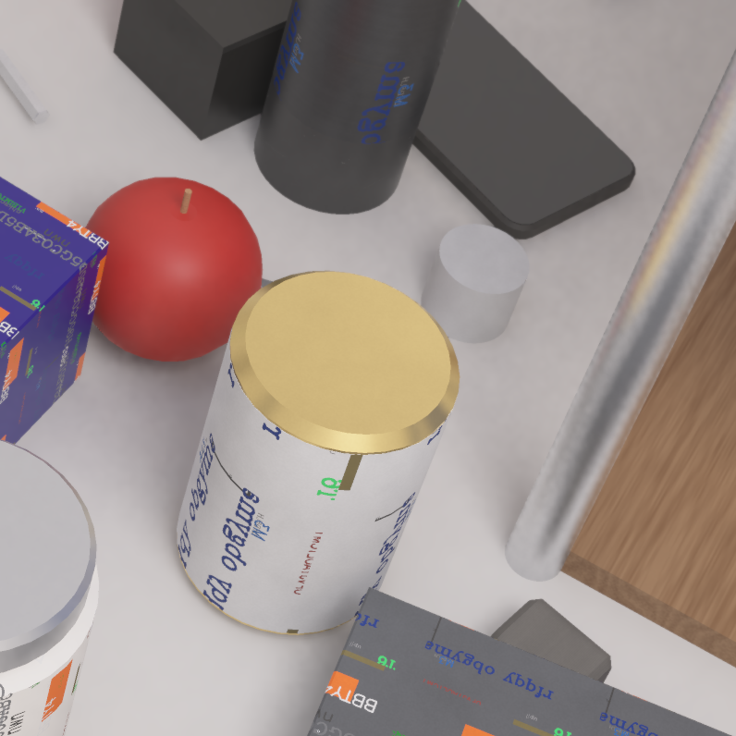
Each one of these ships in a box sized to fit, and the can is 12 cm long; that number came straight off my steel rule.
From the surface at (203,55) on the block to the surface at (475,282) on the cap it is 13.2 cm.
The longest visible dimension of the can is 12 cm.
